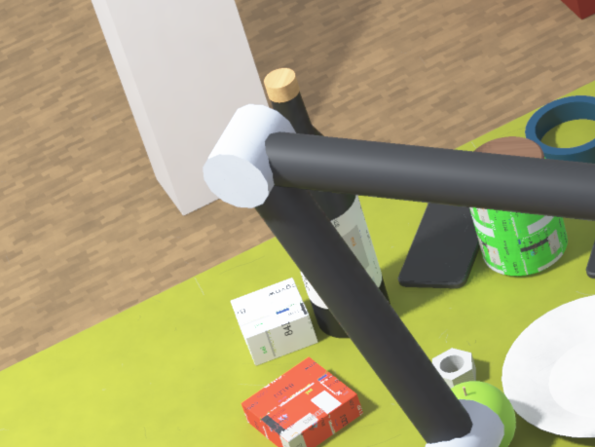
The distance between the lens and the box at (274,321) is 2.67 m.
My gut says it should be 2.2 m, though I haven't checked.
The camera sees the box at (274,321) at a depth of 2.67 m.
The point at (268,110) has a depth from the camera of 2.24 m.
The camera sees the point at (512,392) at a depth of 2.54 m.
